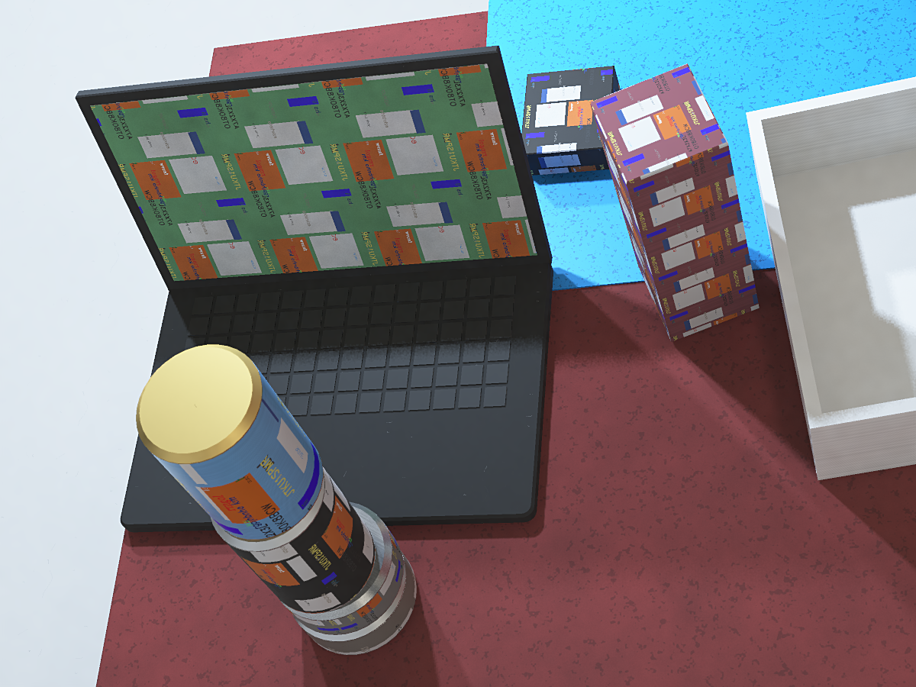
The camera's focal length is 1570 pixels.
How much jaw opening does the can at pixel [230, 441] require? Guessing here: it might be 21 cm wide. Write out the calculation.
Distance: about 87.3 cm
Endpoints: (183, 487), (279, 398)
Apparent size = sqrt((279 - 183)^2 + (487 - 398)^2) = 131 px
Real size = distance * apparent size / focal length = 87.3 * 131 / 1570 = 7.3 cm
